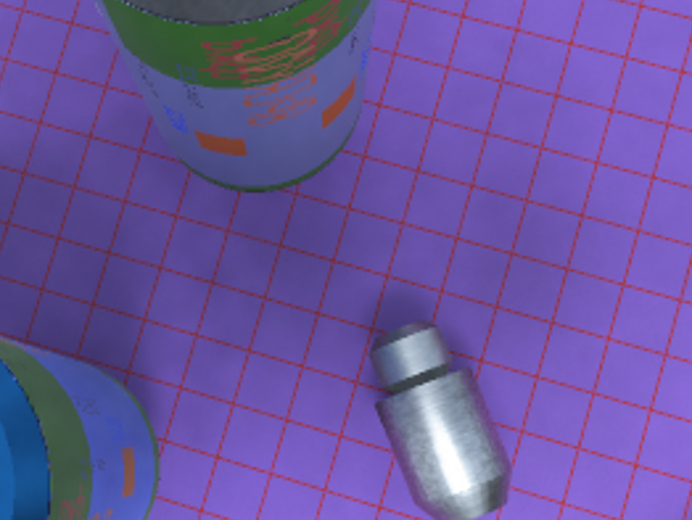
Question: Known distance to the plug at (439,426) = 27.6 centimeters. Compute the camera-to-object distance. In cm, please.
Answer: 27.6 centimeters

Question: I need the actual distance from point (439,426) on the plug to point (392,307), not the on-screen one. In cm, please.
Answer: 3.9 centimeters

